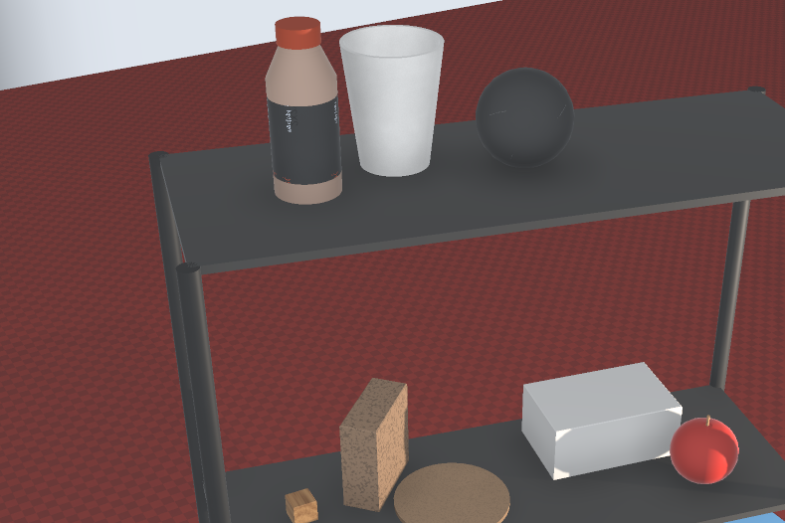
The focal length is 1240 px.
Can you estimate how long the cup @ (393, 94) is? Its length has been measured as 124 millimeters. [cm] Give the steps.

True size ≈ 12.4 cm (given)
Answer: 12.4 cm
